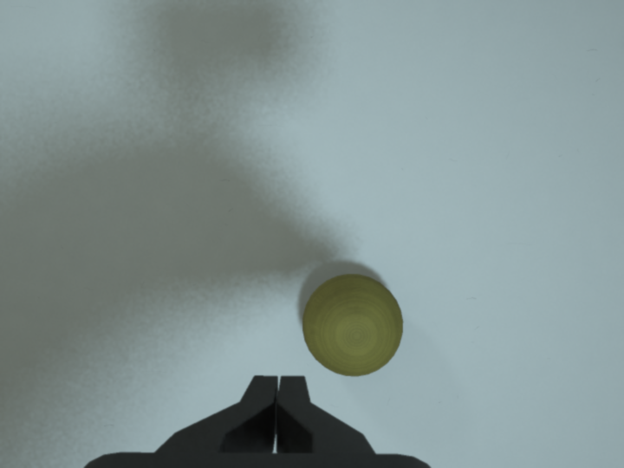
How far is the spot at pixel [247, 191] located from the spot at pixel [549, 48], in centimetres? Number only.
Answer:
24.4
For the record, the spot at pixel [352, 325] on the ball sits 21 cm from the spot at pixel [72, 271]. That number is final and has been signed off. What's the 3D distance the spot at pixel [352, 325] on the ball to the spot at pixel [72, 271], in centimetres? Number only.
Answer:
21
